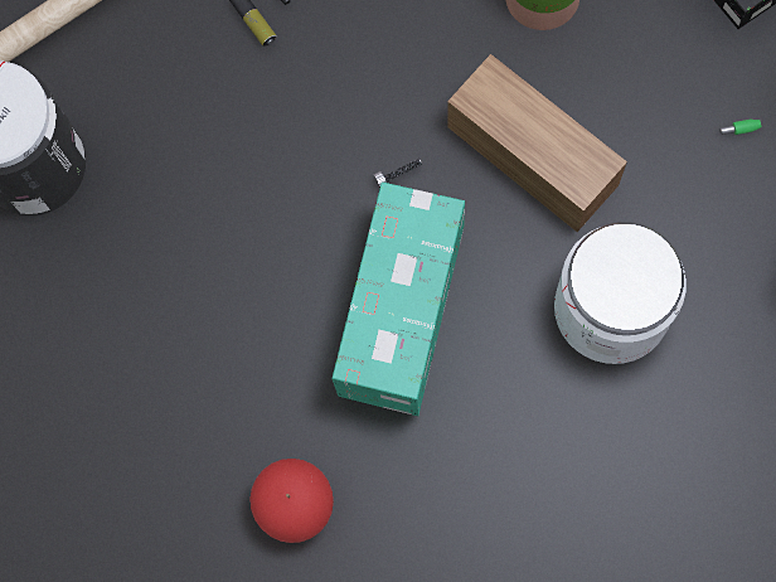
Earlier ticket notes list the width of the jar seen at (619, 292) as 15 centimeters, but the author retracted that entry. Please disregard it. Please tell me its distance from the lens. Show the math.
Physical size ~ 8.4 cm
Edges: (565, 266), (673, 320)
Size in pixels = sqrt((673 - 565)**2 + (320 - 266)**2) = 121 px
Focal length ~ 1870 px
Distance from the camera = focal length * physical size / size in pixels = 1870 * 8.4 / 121 = 129.8 cm
